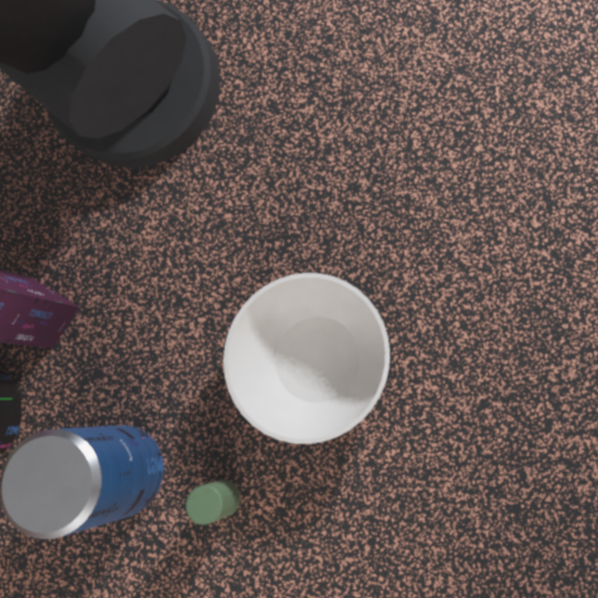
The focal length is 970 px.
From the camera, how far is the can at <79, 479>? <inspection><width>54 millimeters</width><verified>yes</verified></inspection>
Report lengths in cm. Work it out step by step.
True size = 5.4 cm (from the question)
Opposite edges: (66, 429), (95, 525)
Size in pixels = √((95 − 66)² + (525 − 429)²) = 100 px
Distance from the camera = focal length × true size ÷ size in pixels = 970 × 5.4 ÷ 100 = 52.4 cm
